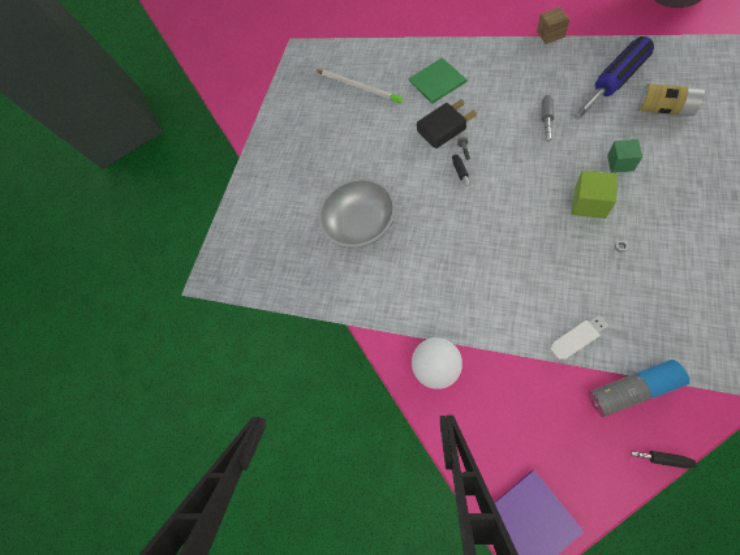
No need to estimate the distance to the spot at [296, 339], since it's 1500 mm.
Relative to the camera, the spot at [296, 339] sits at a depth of 1500 mm.
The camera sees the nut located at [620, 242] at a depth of 423 mm.
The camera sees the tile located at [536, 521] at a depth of 345 mm.
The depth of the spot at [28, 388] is 1680 mm.
